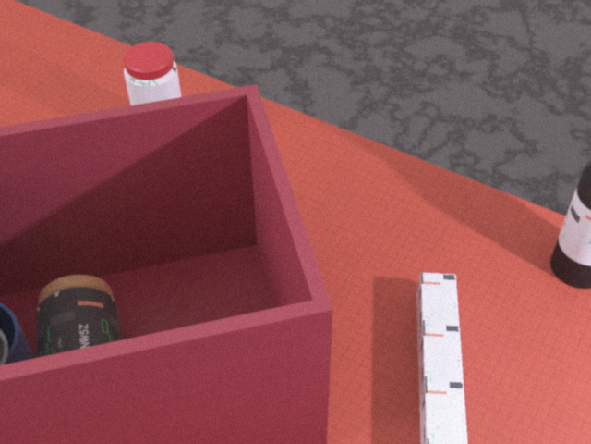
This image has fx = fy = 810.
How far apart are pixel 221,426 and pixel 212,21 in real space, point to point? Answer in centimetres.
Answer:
228 centimeters
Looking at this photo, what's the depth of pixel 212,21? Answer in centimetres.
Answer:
277.6 centimeters
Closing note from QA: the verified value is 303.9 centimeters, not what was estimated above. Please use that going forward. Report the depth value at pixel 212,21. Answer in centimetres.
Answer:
303.9 centimeters
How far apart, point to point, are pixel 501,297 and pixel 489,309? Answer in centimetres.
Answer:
2.4 centimeters
